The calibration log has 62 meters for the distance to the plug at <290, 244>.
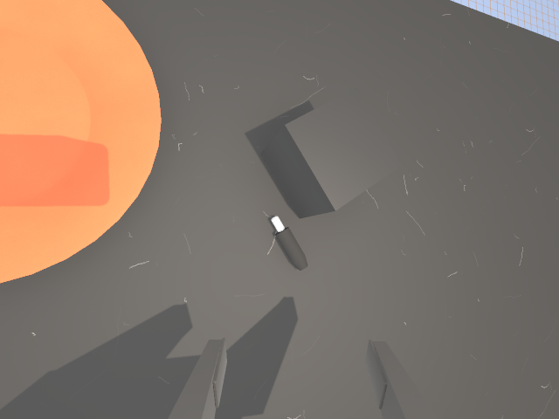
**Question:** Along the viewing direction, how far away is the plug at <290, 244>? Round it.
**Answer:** I think there's been a mix-up: it looks like 0.2 meters, not 62 meters.

